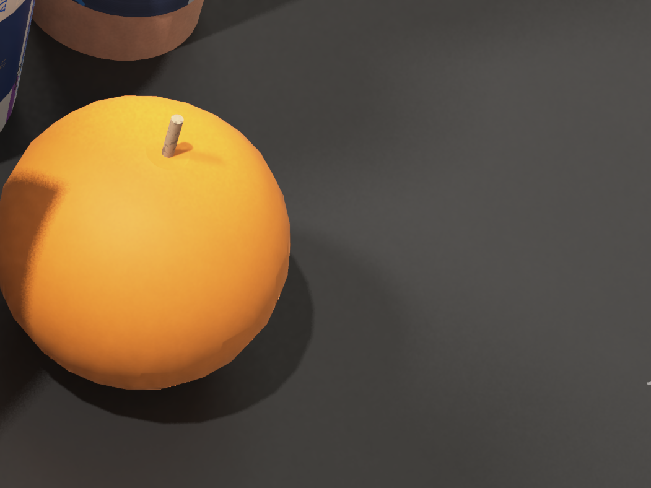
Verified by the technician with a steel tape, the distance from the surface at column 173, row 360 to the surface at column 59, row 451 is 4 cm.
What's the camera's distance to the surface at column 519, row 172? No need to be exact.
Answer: 62 cm
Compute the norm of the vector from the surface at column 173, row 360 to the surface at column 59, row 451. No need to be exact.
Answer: 4 cm
